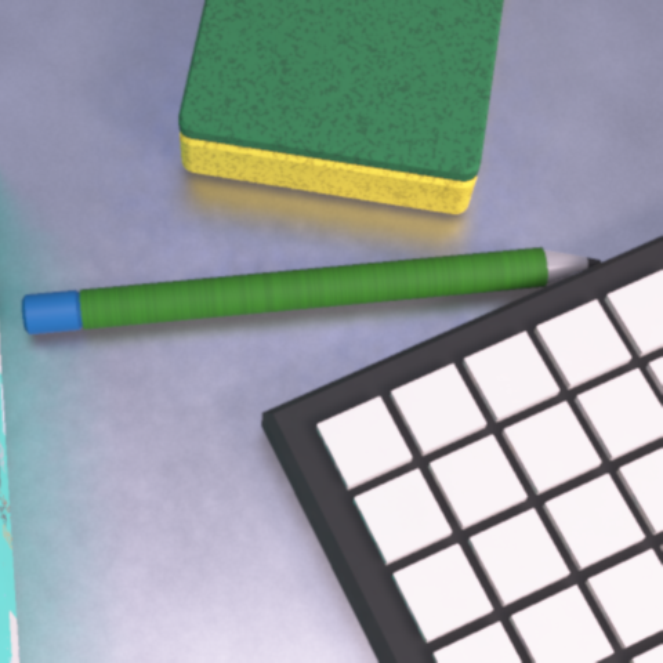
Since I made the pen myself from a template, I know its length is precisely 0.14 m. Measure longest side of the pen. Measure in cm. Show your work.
True size = 14.0 cm (from the question)
No estimate is needed, so the answer is 14.0 cm.
